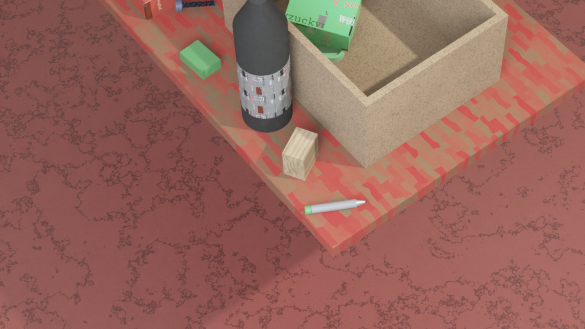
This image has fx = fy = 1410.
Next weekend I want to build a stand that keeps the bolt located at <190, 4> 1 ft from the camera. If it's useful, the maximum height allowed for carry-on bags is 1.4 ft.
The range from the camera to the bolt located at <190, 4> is 8.4 ft.
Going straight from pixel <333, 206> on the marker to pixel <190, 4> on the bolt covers 1.7 ft.
